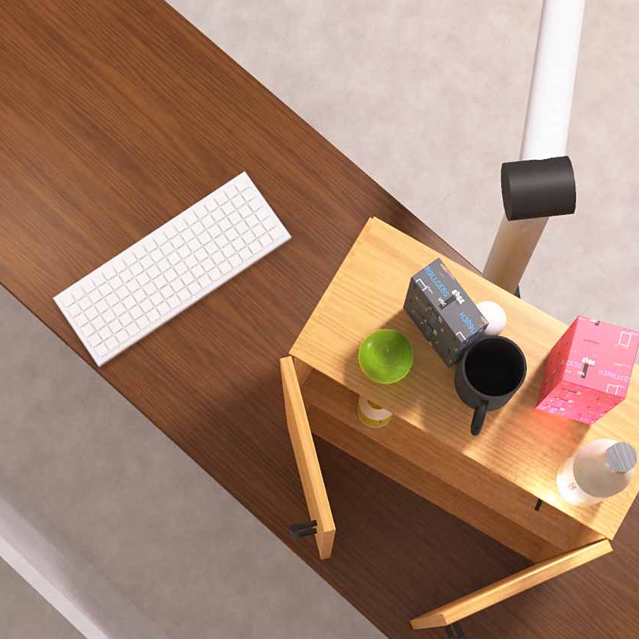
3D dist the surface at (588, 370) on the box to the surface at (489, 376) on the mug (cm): 21
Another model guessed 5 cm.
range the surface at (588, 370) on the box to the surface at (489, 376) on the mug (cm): 21
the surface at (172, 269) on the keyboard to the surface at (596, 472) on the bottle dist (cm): 99
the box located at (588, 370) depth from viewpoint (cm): 161
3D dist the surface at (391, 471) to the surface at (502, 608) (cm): 26
